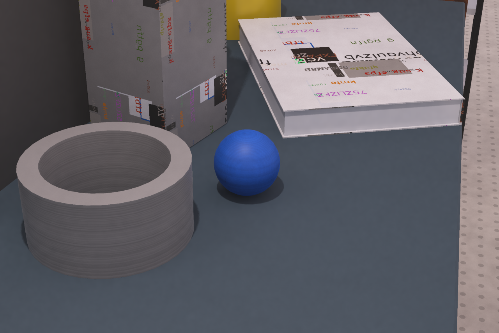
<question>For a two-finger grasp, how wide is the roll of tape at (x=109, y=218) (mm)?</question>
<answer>96 mm</answer>
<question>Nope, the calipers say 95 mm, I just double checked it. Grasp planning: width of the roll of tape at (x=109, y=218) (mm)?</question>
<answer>95 mm</answer>
